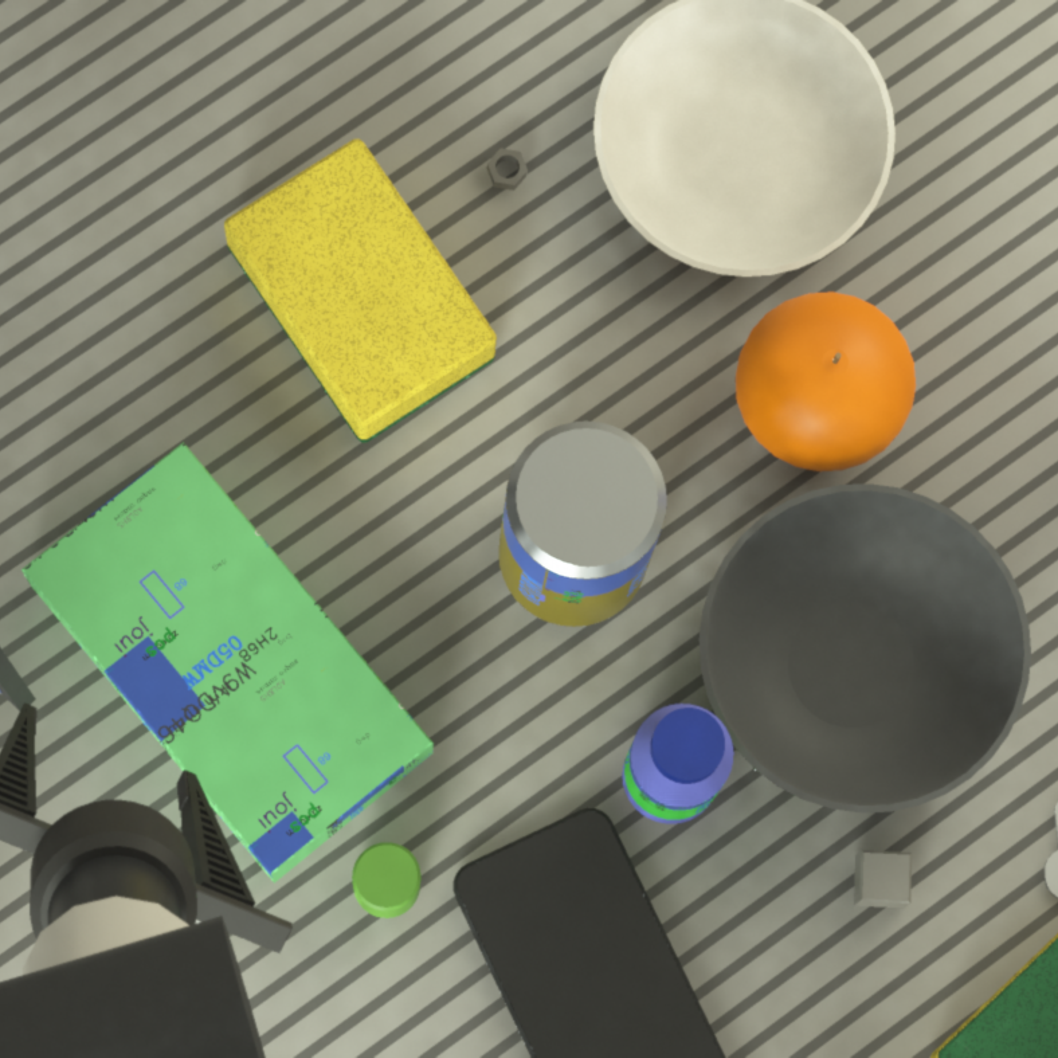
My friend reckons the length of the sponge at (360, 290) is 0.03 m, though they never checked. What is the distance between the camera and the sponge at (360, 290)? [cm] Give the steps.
Physical size ≈ 11.5 cm
Edge pixels: (287, 182), (434, 397)
Size in the image = √((434 − 287)² + (397 − 182)²) = 260 px
Focal length ≈ 3460 px
Distance from the camera = focal length × physical size / size in the image = 3460 × 11.5 / 260 = 153.0 cm
